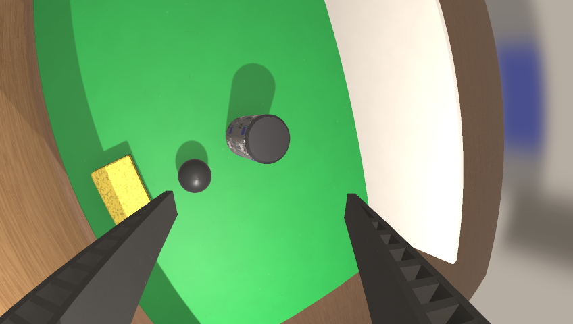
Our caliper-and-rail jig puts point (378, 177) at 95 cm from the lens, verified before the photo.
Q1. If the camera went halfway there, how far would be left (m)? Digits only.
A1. 0.475

